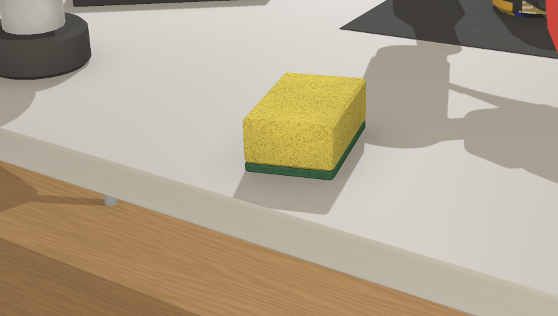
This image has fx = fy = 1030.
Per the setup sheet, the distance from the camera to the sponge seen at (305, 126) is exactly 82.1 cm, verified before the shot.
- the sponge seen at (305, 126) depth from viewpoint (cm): 82.1
